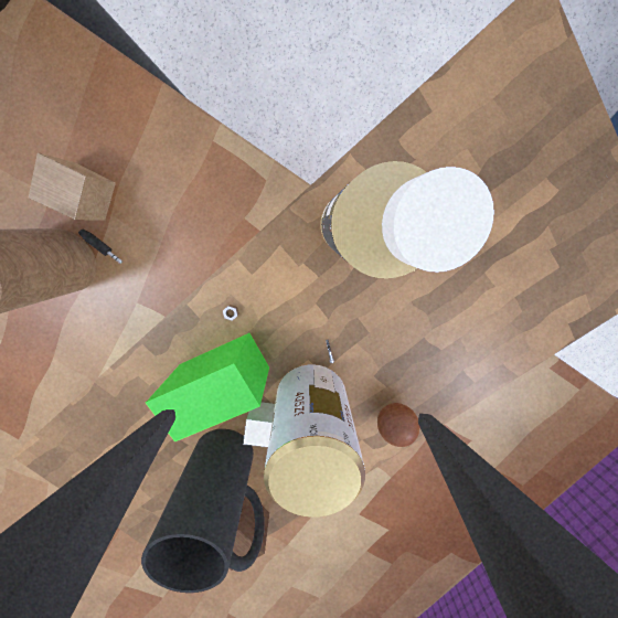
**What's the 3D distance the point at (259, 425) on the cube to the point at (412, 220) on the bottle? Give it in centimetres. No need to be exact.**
~25 cm

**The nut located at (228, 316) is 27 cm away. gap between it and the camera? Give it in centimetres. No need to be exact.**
27 cm

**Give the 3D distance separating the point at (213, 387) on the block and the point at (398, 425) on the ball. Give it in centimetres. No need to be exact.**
~18 cm

